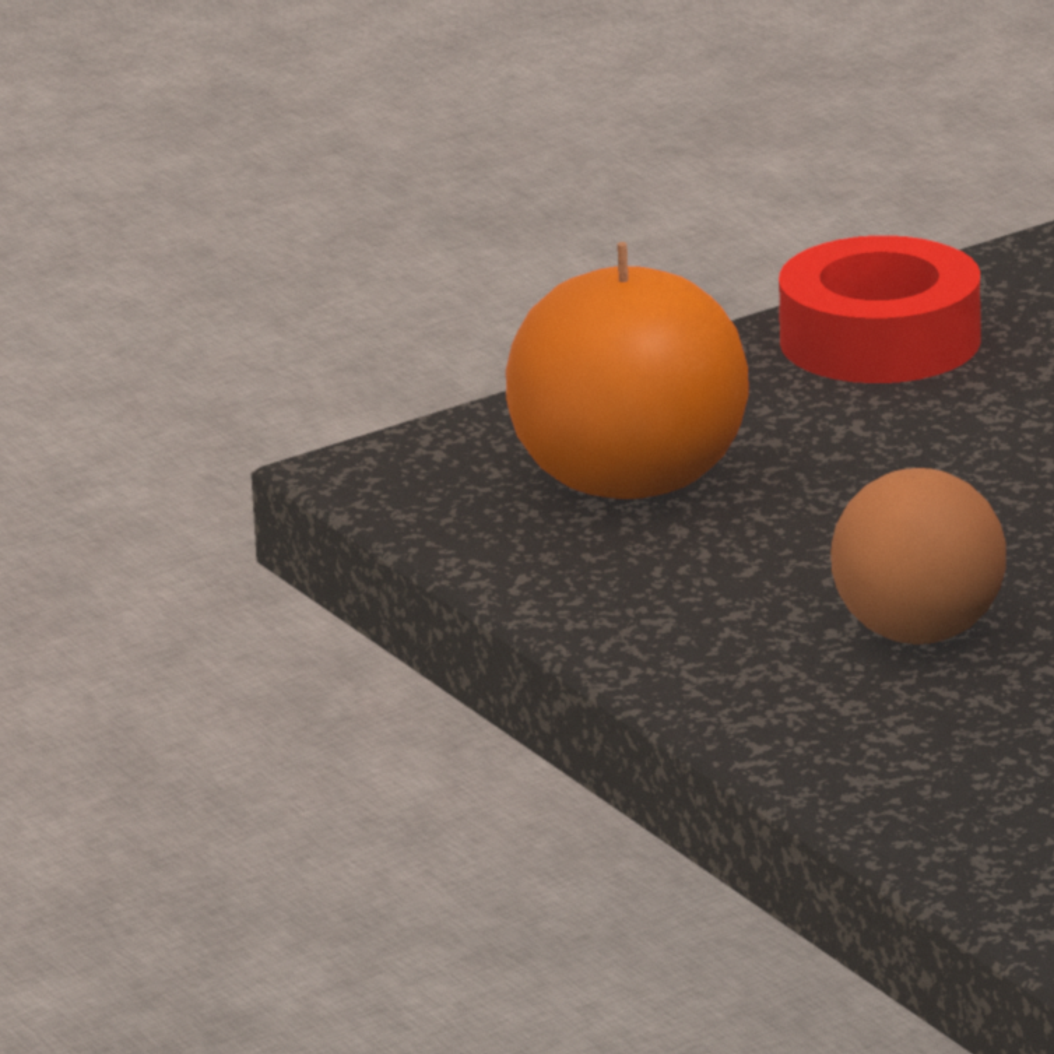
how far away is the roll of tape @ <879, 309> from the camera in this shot 177 cm
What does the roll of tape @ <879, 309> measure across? 5 cm
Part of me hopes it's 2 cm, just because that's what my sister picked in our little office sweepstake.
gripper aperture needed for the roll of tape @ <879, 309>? 5 cm
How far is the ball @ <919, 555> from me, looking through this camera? 162 cm
